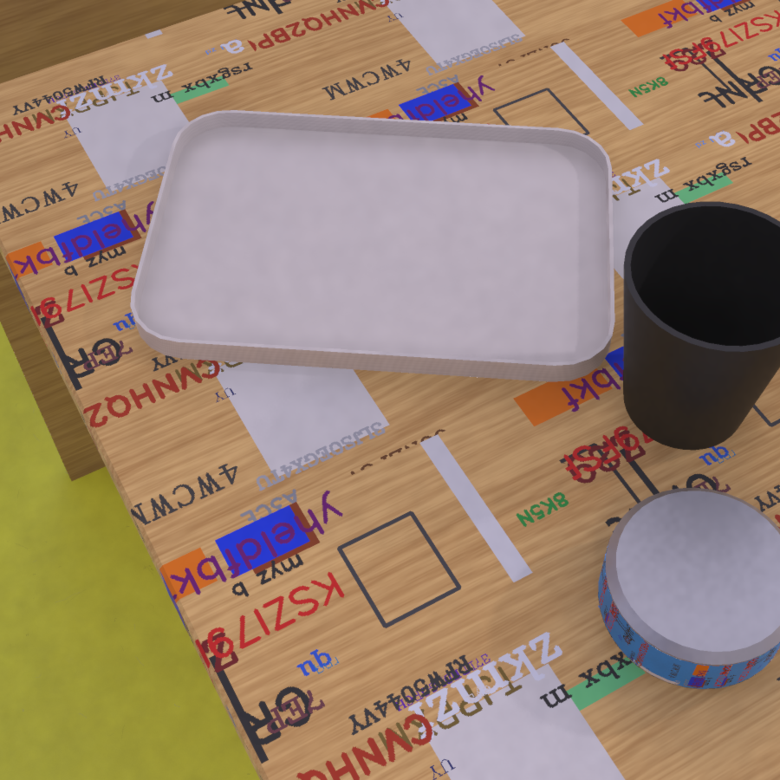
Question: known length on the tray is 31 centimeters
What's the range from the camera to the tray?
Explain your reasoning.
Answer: True span: about 31.0 cm (your figure)
Opposite edges: (149, 229), (613, 258)
Apparent span = sqrt((613 - 149)^2 + (258 - 229)^2) = 465 px
Focal length: about 1230 px
Depth = focal length * true span / apparent span = 1230 * 31.0 / 465 = 82.0 cm
